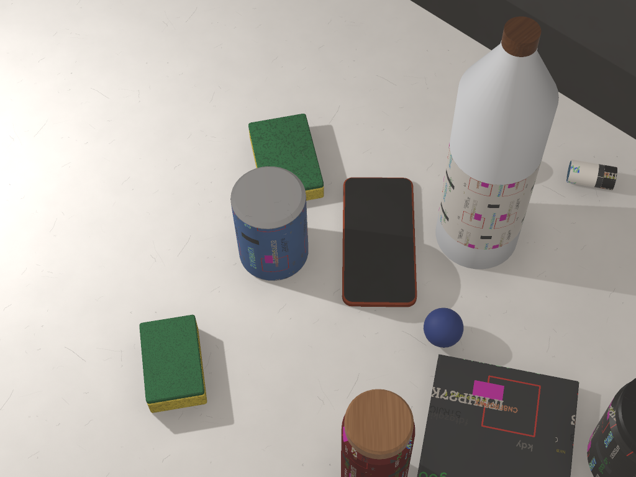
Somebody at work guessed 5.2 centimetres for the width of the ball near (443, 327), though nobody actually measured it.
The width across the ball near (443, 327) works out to 3.9 centimetres.
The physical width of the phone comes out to 7.7 centimetres.
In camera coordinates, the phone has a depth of 105 centimetres.
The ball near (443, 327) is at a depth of 96.3 centimetres.
